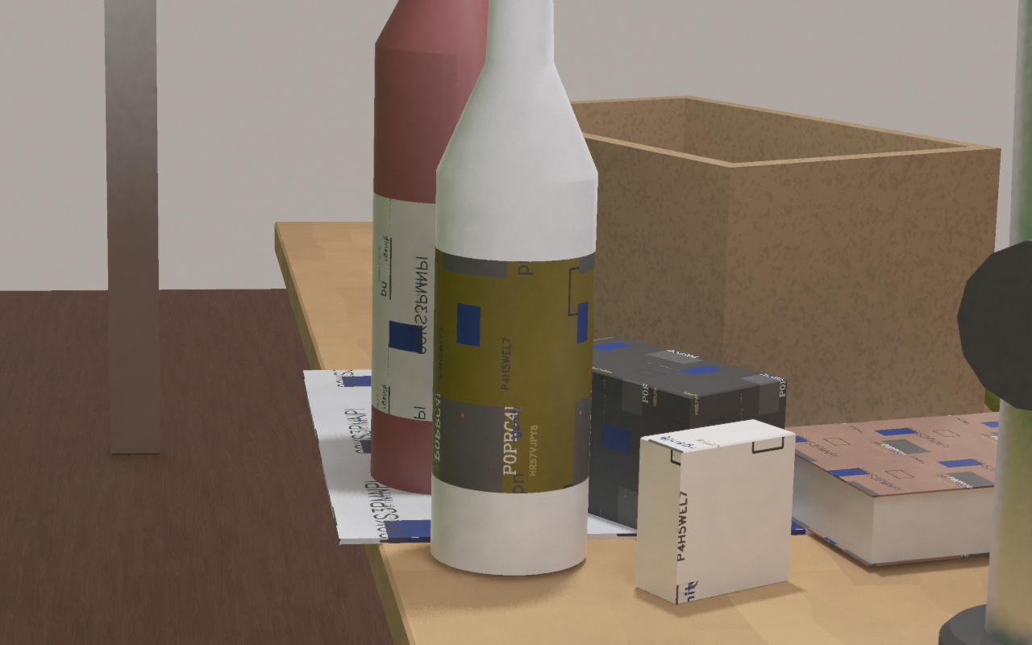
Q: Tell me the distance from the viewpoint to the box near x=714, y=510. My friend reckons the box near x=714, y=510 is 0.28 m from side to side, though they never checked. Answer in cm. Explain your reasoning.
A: Physical size ≈ 7.5 cm
Endpoints: (637, 509), (790, 514)
Apparent size = √((790 - 637)² + (514 - 509)²) = 153 px
Focal length ≈ 2290 px
Depth = focal length · physical size / apparent size = 2290 · 7.5 / 153 = 112.3 cm
